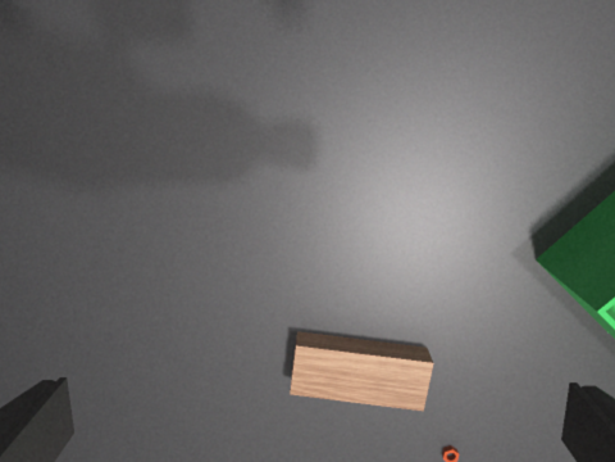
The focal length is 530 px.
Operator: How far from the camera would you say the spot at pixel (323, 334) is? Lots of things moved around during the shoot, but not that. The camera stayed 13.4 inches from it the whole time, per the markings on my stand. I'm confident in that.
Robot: 13.4 inches
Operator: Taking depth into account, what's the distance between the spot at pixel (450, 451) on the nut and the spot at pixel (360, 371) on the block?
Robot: 3.7 inches
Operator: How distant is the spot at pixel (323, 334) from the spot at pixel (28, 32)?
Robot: 9.8 inches
